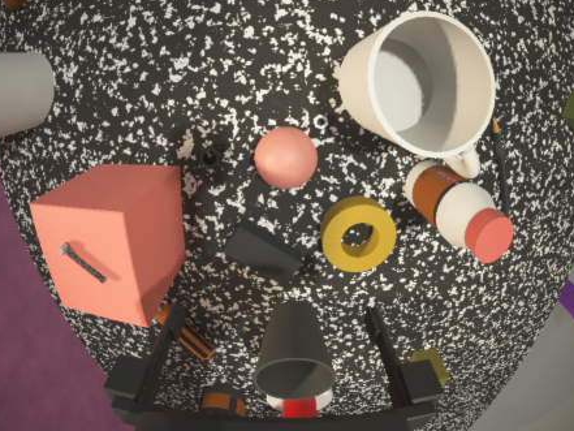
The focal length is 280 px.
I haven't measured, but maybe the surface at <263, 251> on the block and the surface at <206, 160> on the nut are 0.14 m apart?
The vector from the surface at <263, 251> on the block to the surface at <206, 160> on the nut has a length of 0.085 m.
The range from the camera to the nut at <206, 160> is 0.209 m.
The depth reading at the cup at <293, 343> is 0.211 m.
